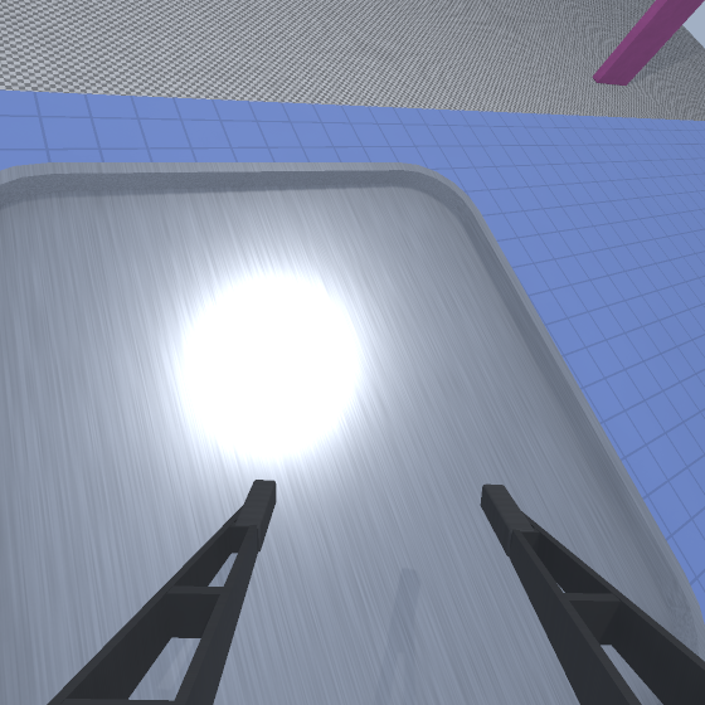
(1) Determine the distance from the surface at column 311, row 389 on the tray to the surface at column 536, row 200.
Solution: 0.242 metres
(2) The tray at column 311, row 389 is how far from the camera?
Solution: 0.178 metres
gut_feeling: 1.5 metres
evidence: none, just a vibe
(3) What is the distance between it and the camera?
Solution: 0.178 metres
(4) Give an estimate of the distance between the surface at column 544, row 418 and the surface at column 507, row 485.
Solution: 0.047 metres
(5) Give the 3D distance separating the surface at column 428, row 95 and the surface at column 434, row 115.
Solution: 1.591 metres
